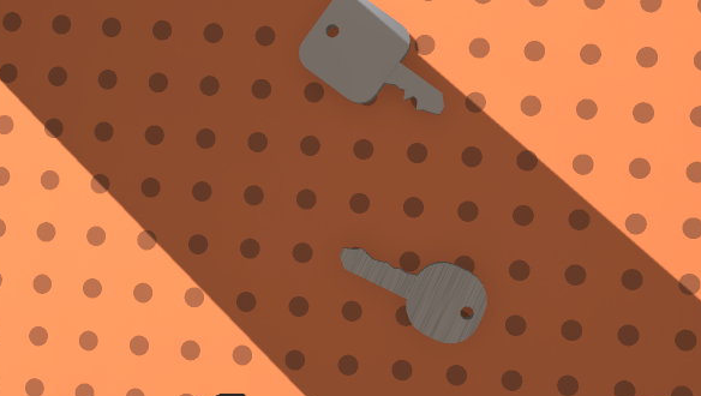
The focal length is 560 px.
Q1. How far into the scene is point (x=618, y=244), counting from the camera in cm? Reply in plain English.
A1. Point (x=618, y=244) sits about 16 centimetres away.

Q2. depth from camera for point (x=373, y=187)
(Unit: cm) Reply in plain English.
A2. The camera is 17 centimetres from point (x=373, y=187).

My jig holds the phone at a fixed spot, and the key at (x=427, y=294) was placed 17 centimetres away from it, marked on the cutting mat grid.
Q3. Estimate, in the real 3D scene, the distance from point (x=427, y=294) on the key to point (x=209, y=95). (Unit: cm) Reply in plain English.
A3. Straight line: 9 centimetres.

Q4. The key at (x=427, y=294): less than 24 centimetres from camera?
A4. Yep.

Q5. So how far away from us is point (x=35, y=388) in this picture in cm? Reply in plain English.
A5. 19 centimetres.

